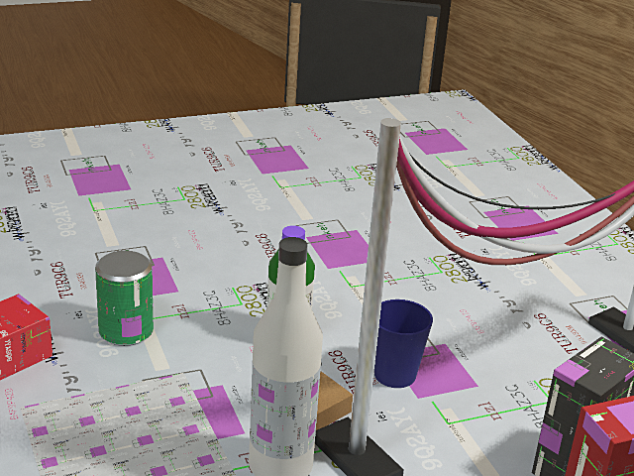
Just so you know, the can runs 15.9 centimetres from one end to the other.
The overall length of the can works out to 15.9 centimetres.
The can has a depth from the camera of 176.5 centimetres.
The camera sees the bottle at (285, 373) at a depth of 145.3 centimetres.
